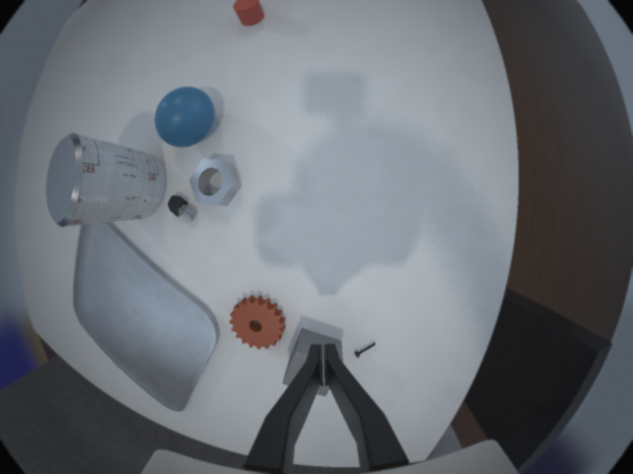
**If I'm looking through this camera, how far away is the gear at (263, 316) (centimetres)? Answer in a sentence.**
I'd say 19.7 cm.

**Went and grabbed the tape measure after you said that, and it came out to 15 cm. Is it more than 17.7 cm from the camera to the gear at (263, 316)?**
no

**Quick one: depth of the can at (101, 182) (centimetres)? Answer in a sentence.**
The camera is 8.9 cm from the can at (101, 182).

